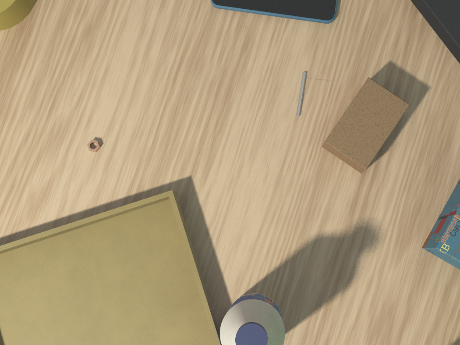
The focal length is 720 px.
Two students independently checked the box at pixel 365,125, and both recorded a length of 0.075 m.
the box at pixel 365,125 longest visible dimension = 0.075 m
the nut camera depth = 0.676 m
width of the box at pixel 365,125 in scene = 0.044 m
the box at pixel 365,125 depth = 0.647 m
